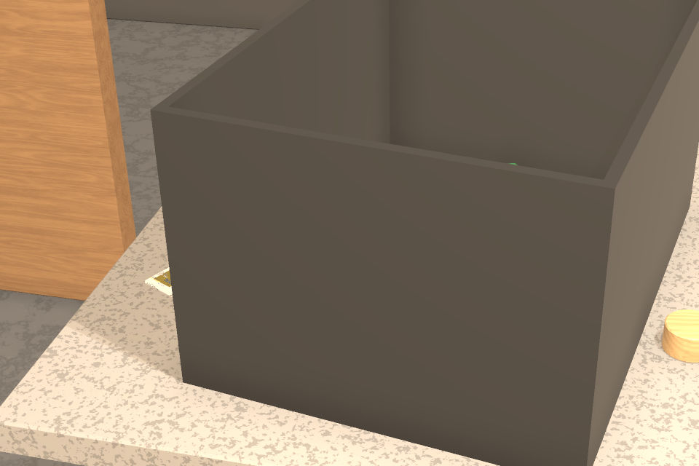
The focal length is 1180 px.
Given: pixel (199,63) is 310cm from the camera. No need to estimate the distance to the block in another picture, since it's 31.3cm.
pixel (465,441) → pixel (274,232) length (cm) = 18.5
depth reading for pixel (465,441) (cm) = 77
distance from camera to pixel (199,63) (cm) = 310
